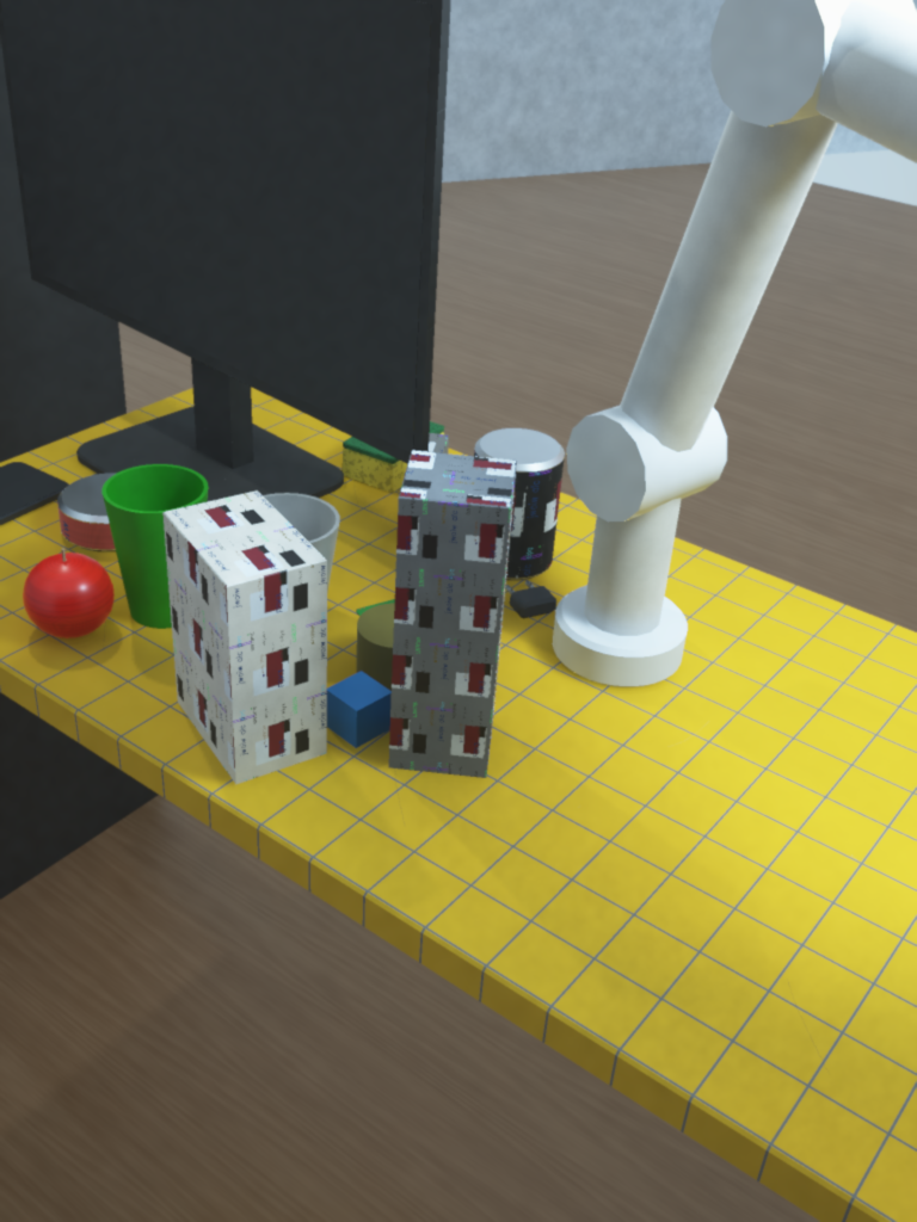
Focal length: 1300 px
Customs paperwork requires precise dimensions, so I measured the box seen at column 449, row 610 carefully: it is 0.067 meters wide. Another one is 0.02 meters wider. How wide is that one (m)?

0.087 meters

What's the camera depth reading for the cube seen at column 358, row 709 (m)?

0.88 meters

